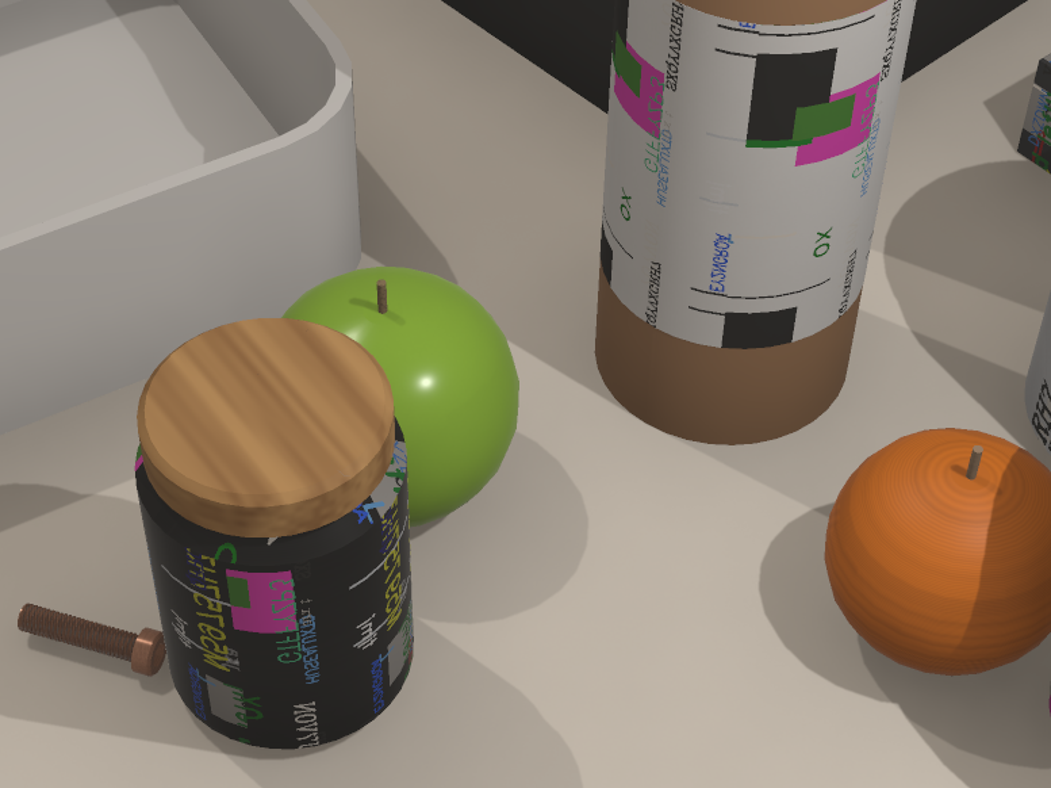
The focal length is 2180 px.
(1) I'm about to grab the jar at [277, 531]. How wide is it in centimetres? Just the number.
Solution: 6.4
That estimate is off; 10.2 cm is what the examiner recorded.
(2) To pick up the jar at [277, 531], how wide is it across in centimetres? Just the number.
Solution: 10.2
